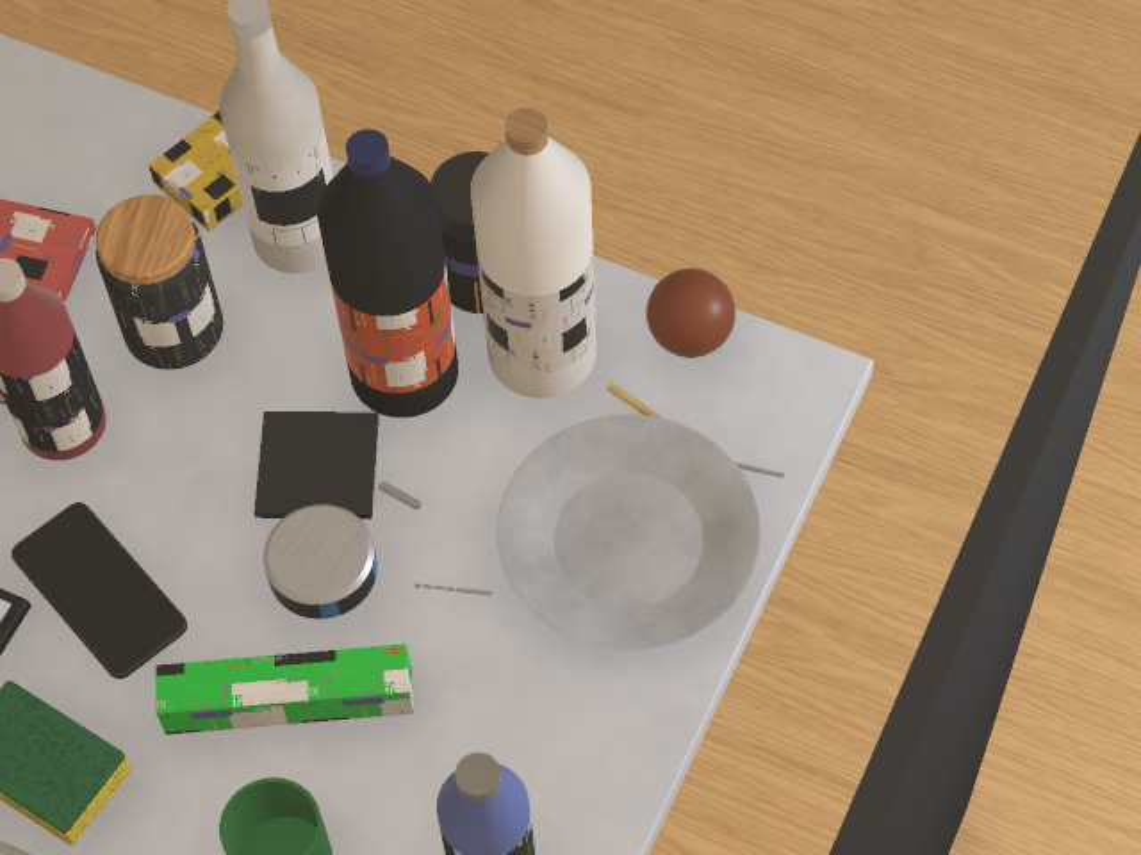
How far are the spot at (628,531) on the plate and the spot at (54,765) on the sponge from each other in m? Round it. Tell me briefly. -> 0.5 meters
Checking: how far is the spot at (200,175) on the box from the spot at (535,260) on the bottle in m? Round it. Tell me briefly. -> Approximately 0.4 meters.
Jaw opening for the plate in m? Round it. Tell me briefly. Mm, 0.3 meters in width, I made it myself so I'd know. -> 0.3 meters wide.
